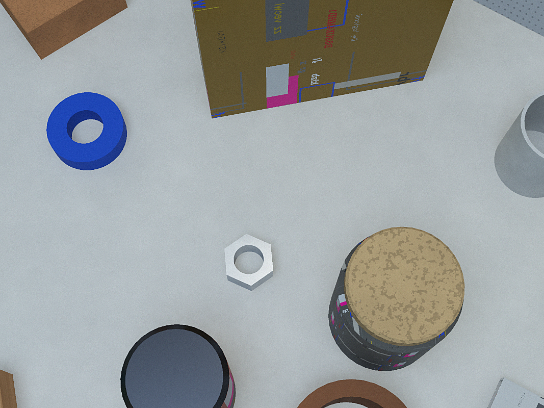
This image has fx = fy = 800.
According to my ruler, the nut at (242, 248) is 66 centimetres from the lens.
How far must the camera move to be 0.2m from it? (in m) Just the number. 0.46
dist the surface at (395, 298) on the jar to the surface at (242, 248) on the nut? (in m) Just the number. 0.167
